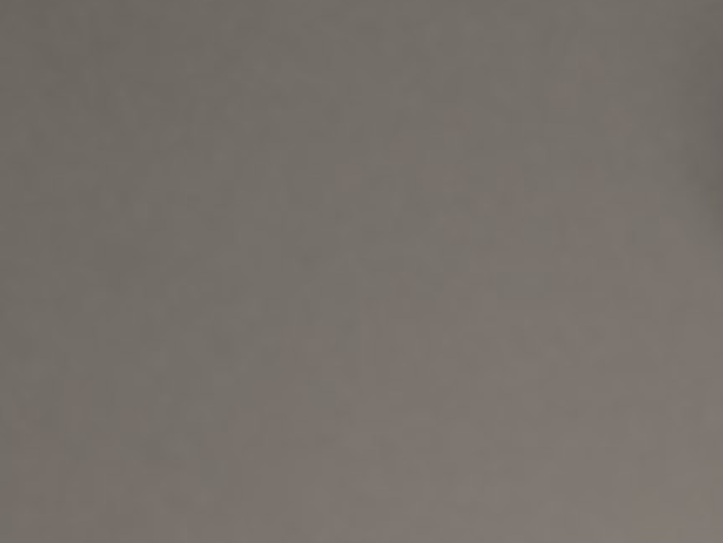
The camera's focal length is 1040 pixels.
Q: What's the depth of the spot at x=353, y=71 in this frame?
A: 15.2 centimetres
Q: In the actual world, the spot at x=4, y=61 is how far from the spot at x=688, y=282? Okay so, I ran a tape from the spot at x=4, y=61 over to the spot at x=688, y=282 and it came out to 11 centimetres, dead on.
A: 11 centimetres
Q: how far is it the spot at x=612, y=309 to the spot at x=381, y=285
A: 3.7 centimetres
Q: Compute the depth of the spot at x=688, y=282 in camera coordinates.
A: 16.5 centimetres
